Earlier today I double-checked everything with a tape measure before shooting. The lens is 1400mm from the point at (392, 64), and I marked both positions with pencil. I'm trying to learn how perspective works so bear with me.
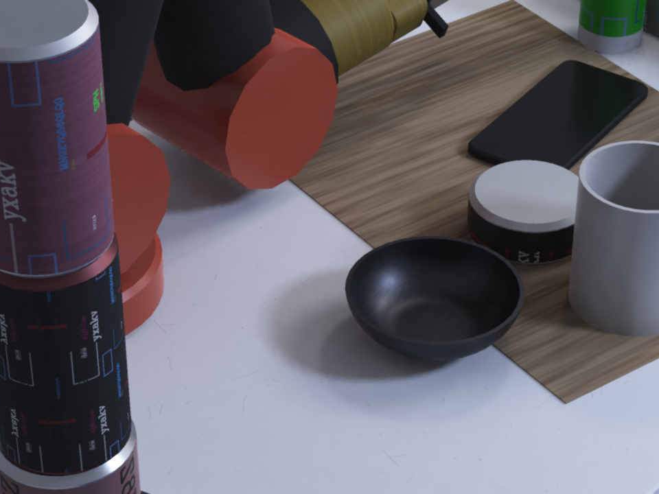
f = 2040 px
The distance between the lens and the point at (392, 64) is 1400mm.
